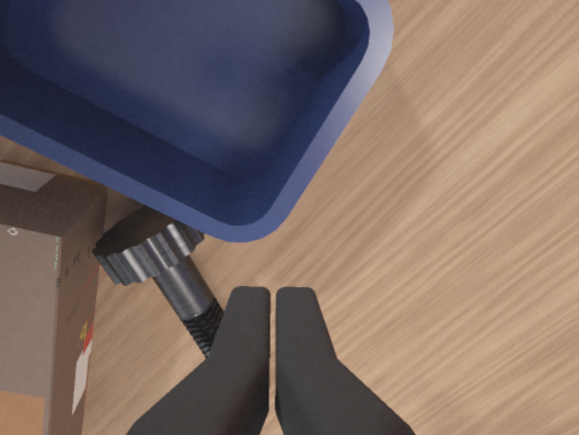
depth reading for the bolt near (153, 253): 17.2 cm.
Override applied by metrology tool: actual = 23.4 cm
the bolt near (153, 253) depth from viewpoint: 23.4 cm.
